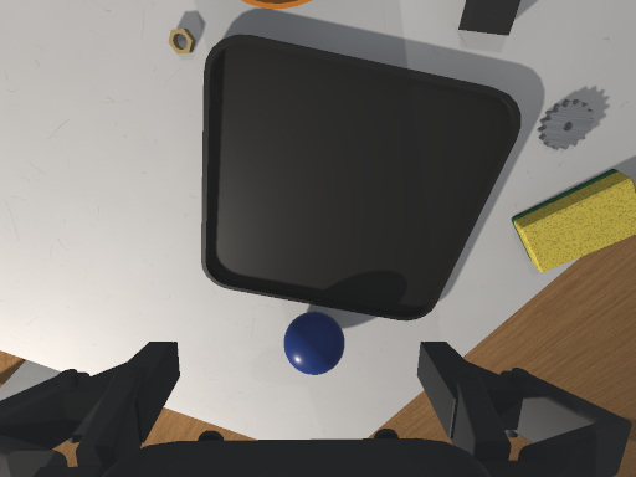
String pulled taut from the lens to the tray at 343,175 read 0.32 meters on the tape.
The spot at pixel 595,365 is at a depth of 1.443 meters.
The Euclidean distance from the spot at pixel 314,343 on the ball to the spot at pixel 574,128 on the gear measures 0.293 meters.
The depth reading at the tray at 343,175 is 0.32 meters.
